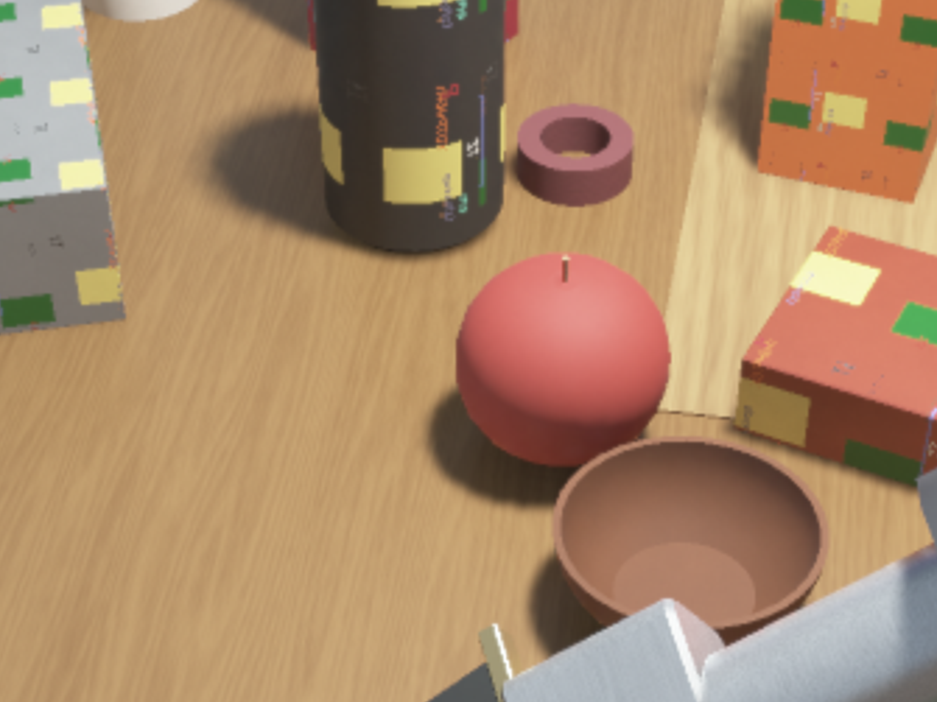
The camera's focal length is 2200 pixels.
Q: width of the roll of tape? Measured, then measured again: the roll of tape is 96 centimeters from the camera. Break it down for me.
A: Distance = 96.0 cm (your figure)
Edge pixels: (518, 155), (630, 155)
Span in the image = 630 - 518 = 112 px
Real span = distance · span in the image / focal length = 96.0 · 112 / 2200 = 4.9 cm
